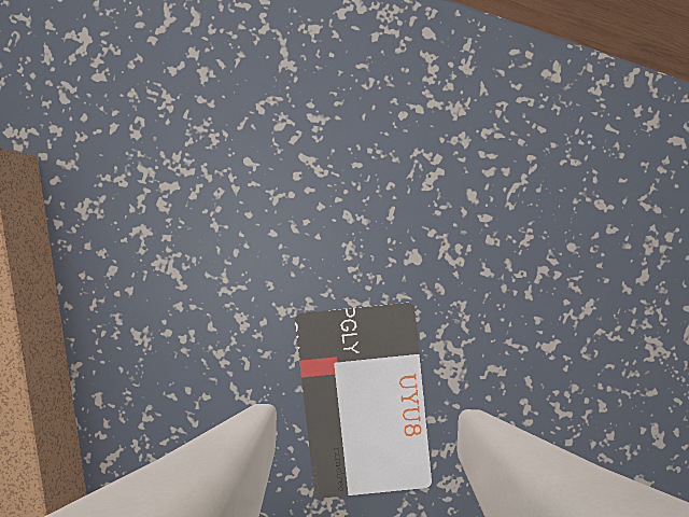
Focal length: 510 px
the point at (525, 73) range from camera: 221 mm
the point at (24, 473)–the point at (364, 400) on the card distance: 141 mm
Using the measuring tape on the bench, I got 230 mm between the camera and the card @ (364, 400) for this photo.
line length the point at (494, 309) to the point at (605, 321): 50 mm
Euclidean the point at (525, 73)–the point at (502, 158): 38 mm
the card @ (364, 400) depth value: 230 mm
